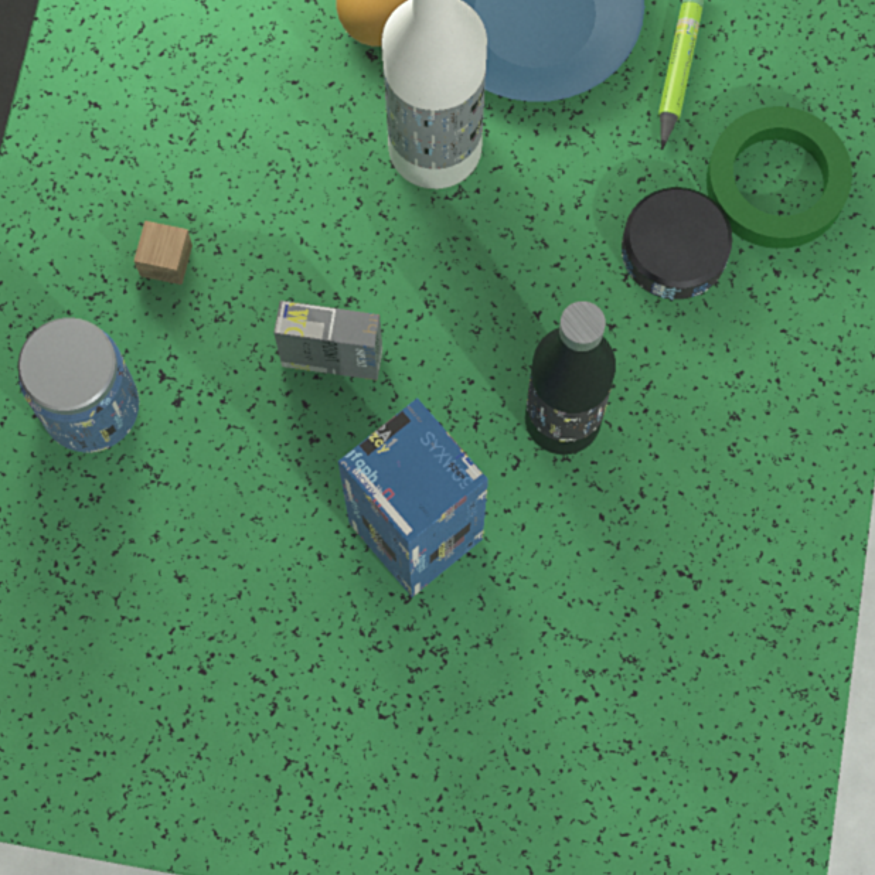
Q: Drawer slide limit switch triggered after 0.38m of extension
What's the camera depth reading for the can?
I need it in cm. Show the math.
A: Actual size ≈ 8.4 cm
Edge pixels: (625, 226), (727, 260)
Size in pixels = sqrt((727 - 625)^2 + (260 - 226)^2) = 108 px
Focal length ≈ 2060 px
Depth = focal length * actual size / size in pixels = 2060 * 8.4 / 108 = 160.2 cm
